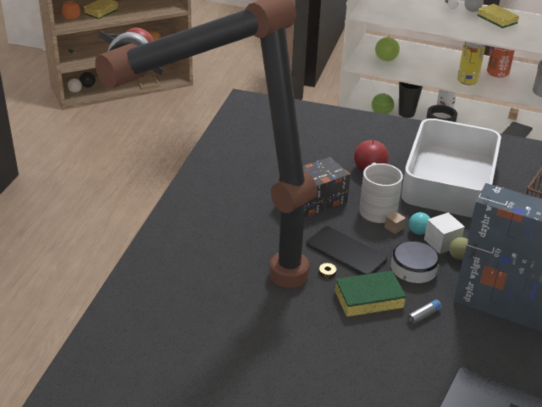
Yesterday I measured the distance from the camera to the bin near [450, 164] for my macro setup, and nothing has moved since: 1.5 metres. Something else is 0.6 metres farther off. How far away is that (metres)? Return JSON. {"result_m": 2.1}
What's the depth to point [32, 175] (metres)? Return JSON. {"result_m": 2.48}
